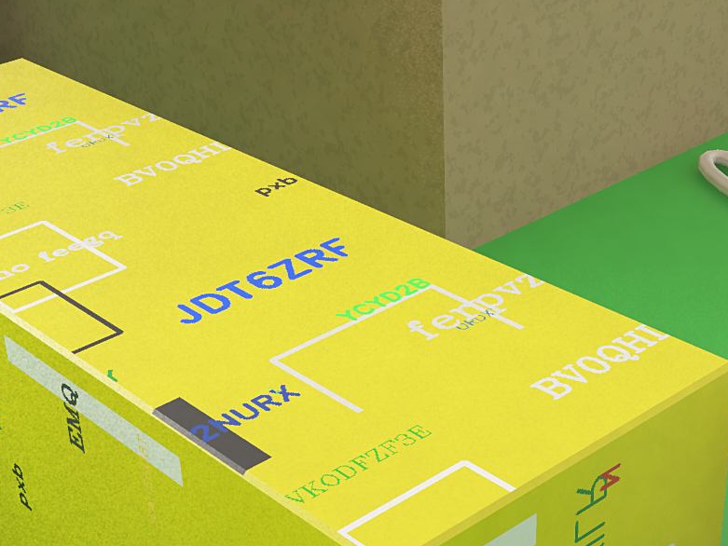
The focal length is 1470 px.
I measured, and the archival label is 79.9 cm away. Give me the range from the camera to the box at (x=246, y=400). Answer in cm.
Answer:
About 21.2 cm.
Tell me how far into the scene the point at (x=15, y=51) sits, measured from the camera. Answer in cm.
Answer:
Somewhere near 54.5 cm.
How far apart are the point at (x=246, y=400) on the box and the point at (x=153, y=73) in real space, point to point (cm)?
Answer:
They're about 28.1 cm apart.
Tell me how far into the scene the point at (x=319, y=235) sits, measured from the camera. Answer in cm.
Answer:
Approximately 26 cm.
